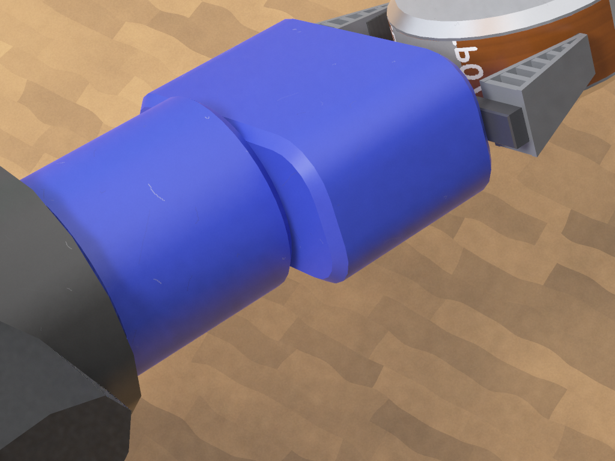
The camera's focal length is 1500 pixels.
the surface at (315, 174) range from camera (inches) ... 16.2
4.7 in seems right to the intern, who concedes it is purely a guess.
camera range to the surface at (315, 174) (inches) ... 16.2
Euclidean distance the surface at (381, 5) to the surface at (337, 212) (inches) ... 5.5
